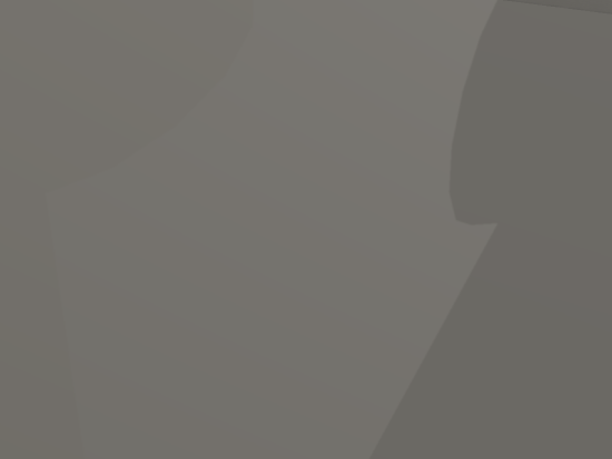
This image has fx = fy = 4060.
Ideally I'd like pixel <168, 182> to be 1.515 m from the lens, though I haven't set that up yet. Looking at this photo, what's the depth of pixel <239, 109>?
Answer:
1.121 m
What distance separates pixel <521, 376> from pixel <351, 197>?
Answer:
0.113 m
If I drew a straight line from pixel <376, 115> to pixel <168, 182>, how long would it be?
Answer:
0.069 m
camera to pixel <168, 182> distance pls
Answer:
1.153 m
